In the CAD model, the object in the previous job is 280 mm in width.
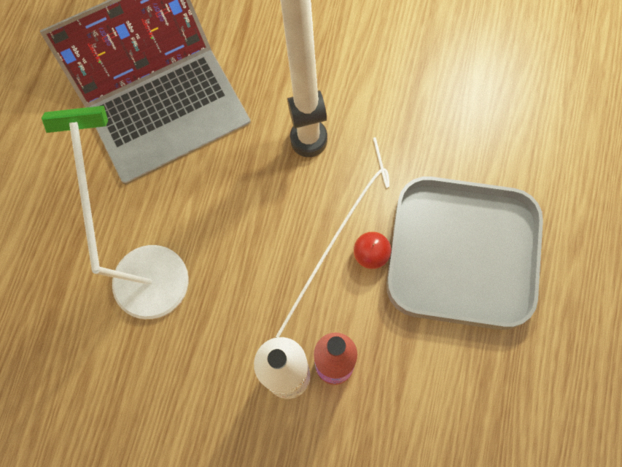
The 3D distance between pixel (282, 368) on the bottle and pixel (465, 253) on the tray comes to 532 mm.
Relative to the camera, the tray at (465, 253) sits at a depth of 1410 mm.
